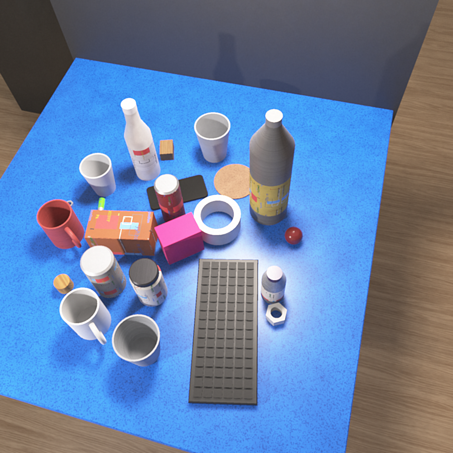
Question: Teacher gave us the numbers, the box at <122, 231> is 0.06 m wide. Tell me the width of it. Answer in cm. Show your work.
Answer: True size = 6.0 cm (from the question)
Answer: 6.0 cm
